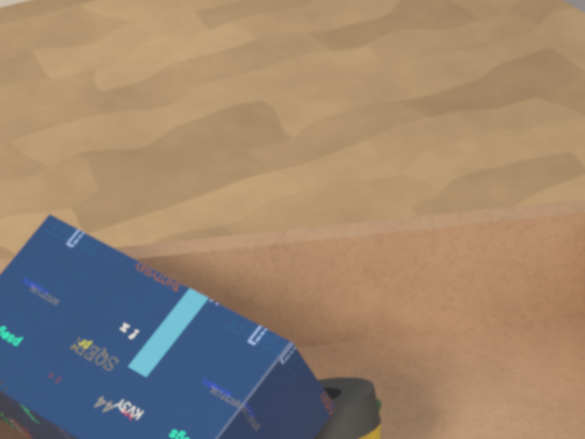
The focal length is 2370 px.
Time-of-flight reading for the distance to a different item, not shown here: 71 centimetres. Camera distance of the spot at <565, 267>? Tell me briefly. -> Estimated at 138.7 centimetres.
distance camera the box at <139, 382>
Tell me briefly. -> Roughly 116.1 centimetres from the viewpoint.
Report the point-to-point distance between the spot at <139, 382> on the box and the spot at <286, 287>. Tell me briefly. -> Close to 21.1 centimetres.
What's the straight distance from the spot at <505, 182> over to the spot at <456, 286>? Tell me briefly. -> Around 18.4 centimetres.
